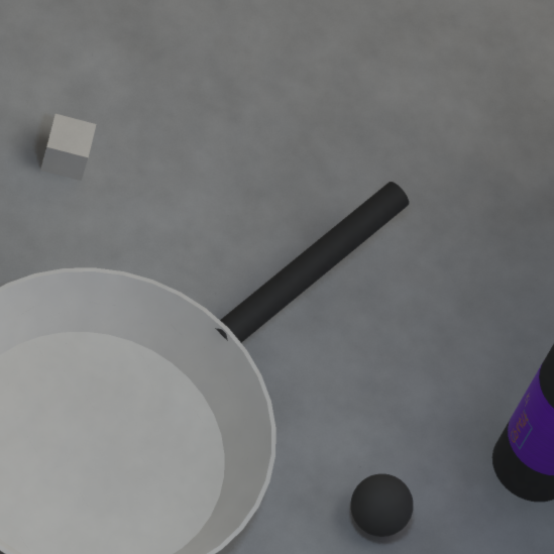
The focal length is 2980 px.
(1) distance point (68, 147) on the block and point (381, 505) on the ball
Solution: 0.35 m
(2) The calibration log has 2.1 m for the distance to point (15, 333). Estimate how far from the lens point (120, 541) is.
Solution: 2.04 m
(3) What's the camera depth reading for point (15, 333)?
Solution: 2.1 m
